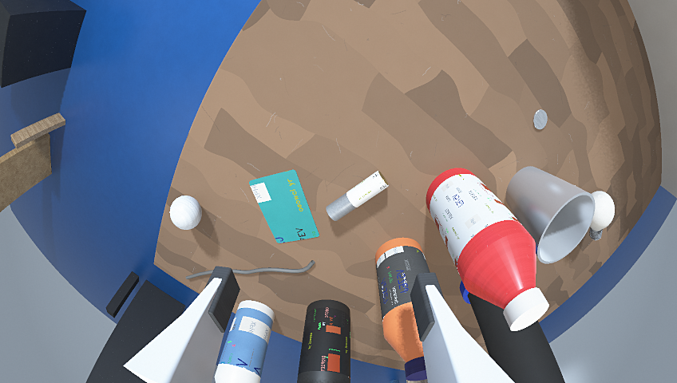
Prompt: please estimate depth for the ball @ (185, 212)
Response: Approximately 22.9 cm

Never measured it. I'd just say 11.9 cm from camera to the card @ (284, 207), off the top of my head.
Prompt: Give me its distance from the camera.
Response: Approximately 25.9 cm

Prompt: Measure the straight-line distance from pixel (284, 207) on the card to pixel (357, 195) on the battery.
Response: Approximately 8.2 cm

